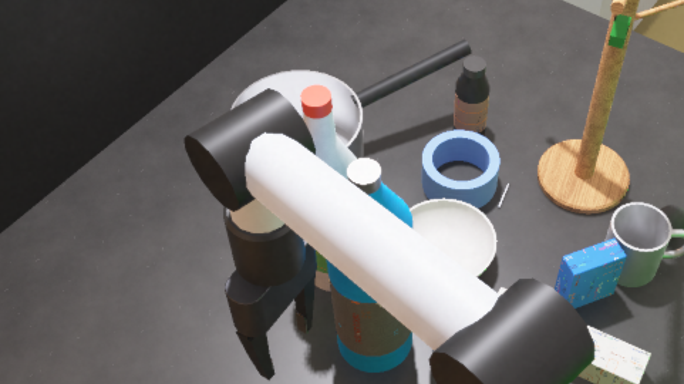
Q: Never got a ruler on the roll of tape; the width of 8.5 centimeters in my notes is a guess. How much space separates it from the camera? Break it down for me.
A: Real size ≈ 9.8 cm
Edge pixels: (423, 169), (498, 169)
Size in pixels = 498 - 423 = 75 px
Focal length ≈ 860 px
Depth = focal length · real size / size in pixels = 860 · 9.8 / 75 = 112.4 cm
